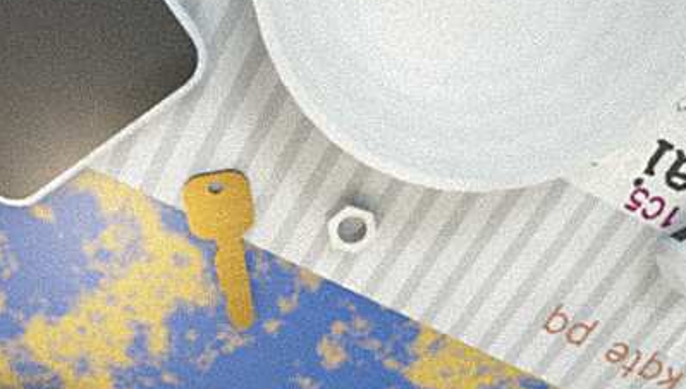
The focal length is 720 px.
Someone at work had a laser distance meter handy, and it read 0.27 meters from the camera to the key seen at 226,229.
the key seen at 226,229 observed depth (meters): 0.27
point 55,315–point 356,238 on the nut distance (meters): 0.13
